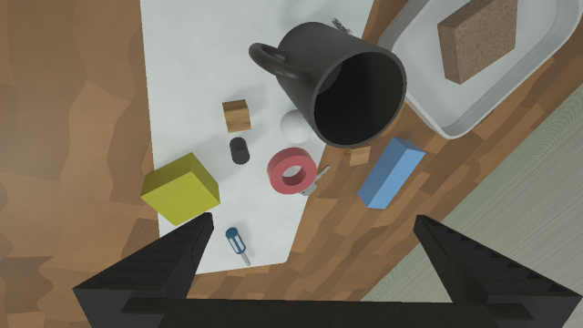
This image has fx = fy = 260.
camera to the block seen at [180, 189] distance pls 26.7 centimeters
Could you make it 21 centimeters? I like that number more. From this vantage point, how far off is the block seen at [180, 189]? 26.7 centimeters
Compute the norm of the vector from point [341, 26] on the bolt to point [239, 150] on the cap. 15.8 centimeters
